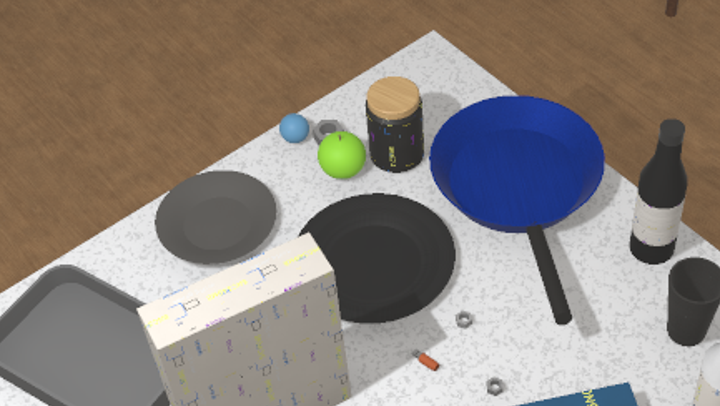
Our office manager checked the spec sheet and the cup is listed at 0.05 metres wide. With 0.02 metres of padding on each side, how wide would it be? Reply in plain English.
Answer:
Going by the figure you gave, it's 0.09 metres.
